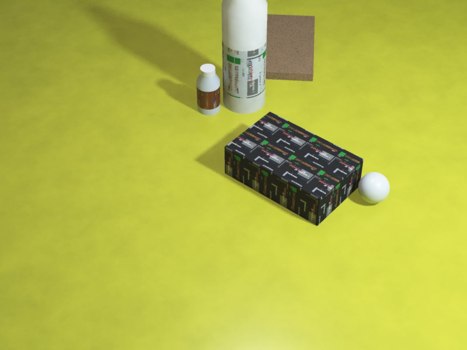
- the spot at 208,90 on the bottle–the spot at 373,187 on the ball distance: 0.4 m
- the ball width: 0.06 m
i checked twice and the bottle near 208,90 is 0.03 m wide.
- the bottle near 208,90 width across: 0.03 m
